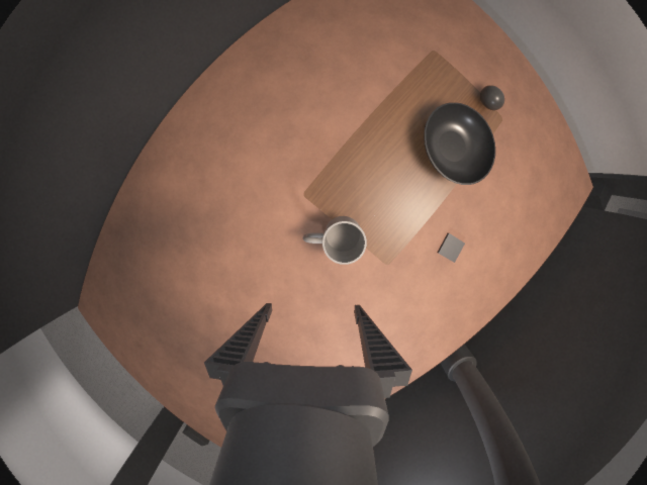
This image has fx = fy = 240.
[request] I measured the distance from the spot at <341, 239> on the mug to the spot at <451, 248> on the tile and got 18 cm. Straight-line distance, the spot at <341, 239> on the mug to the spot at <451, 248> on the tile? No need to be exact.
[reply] 18 cm
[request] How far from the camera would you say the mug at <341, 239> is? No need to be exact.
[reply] 36 cm
